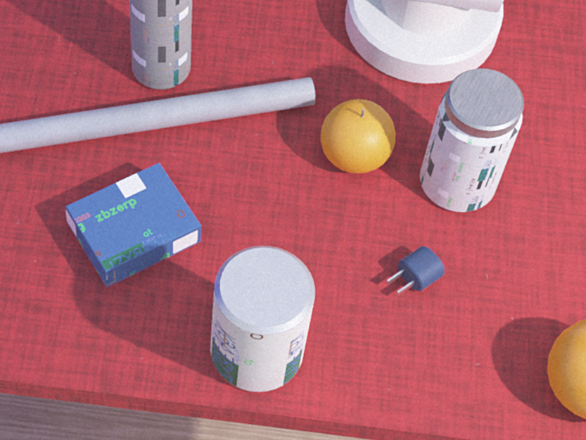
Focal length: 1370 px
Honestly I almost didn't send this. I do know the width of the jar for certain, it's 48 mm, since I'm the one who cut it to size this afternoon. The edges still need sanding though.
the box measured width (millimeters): 71
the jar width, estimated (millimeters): 48
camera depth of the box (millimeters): 859
